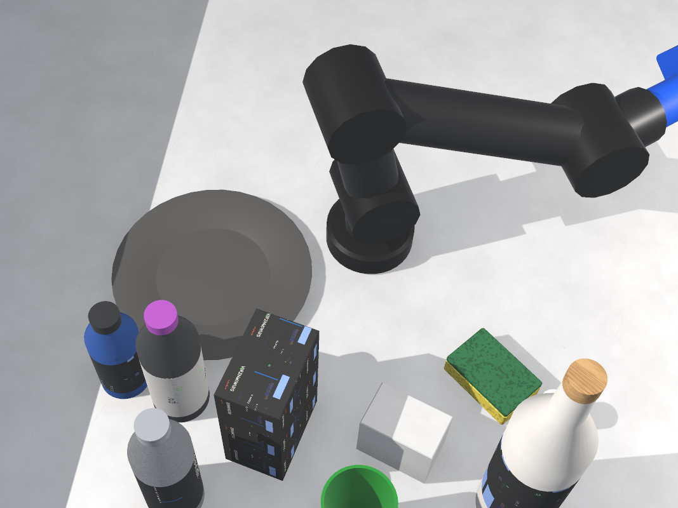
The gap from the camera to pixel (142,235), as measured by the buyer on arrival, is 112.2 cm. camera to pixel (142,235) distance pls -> 112.2 cm.
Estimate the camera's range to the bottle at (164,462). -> 83.7 cm.
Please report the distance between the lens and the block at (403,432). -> 94 cm.
